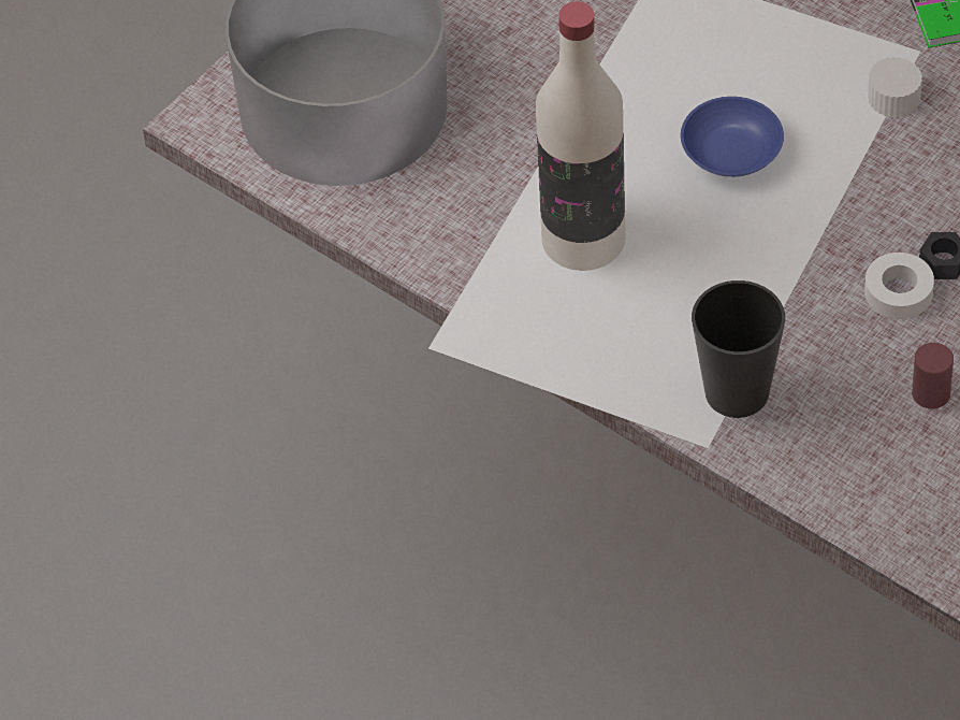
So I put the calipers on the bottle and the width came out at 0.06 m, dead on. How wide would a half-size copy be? 0.03 m.
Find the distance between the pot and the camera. 2.94 m.
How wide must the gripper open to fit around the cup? 0.06 m.
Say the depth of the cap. 2.88 m.
